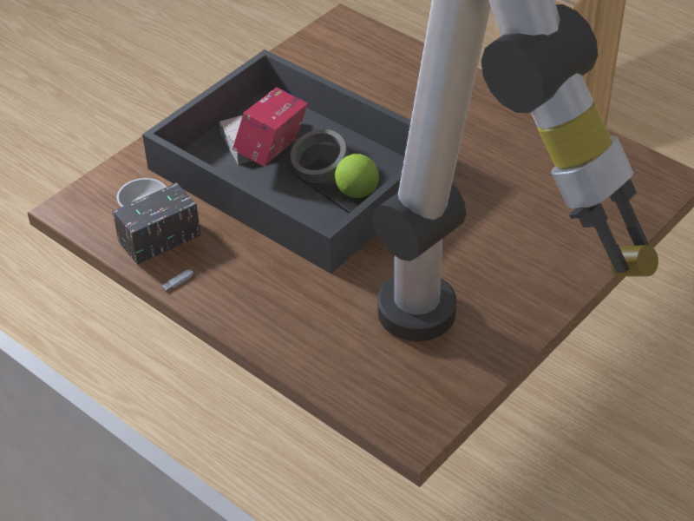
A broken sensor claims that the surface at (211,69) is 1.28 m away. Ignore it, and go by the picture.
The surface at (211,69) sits 3.77 m from the camera.
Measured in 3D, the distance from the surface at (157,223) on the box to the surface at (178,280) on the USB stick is 0.09 m.
